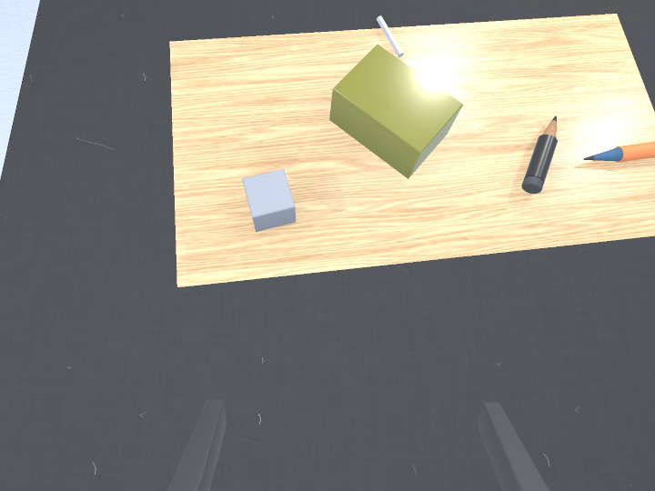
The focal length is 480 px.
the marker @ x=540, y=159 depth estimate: 45.5 cm.
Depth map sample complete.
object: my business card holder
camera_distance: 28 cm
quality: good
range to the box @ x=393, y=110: 42.4 cm.
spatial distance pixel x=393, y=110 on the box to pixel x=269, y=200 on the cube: 13.6 cm.
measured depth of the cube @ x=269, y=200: 40.6 cm.
